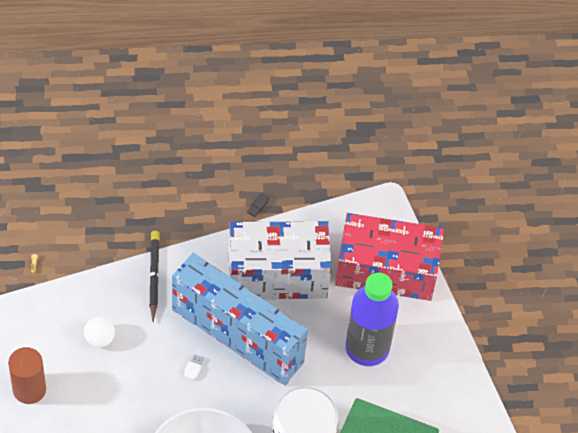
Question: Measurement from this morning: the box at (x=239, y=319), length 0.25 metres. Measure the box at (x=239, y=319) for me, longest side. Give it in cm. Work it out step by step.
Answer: True span = 25.0 cm (given)
There's nothing to calculate: the length is 25.0 cm.
